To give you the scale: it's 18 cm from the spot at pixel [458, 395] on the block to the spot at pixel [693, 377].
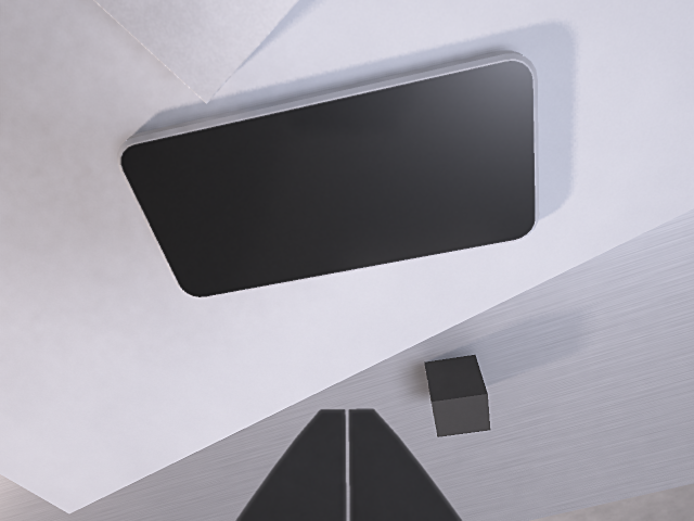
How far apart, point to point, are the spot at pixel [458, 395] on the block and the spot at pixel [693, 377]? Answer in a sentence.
The spot at pixel [458, 395] on the block and the spot at pixel [693, 377] are 18 cm apart.
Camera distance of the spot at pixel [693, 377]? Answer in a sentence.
The spot at pixel [693, 377] is at a depth of 35.6 cm.
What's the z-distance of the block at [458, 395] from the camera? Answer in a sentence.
The block at [458, 395] has a depth from the camera of 31.7 cm.
